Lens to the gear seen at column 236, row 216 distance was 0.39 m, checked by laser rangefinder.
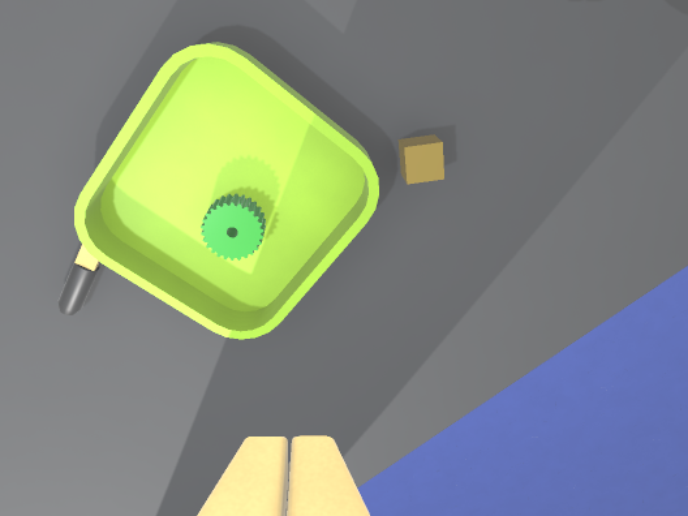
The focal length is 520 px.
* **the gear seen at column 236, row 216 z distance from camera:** 0.39 m.
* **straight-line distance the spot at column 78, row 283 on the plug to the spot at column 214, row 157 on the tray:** 0.15 m.
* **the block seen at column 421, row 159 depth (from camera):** 0.38 m.
